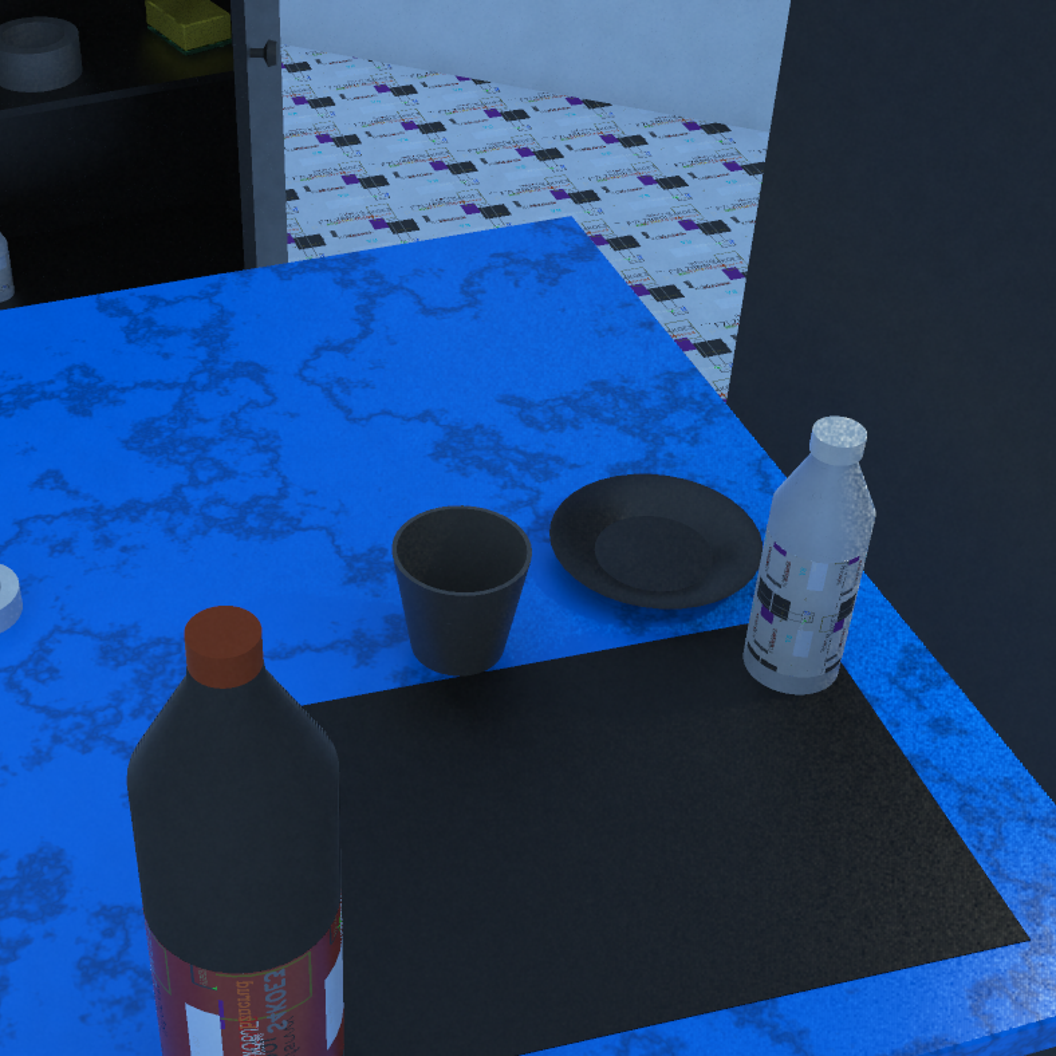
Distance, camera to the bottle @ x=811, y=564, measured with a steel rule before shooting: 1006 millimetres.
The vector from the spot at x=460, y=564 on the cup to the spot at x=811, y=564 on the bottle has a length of 223 millimetres.
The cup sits 1113 millimetres from the camera.
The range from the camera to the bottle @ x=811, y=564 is 1006 millimetres.
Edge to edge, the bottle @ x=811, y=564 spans 58 millimetres.
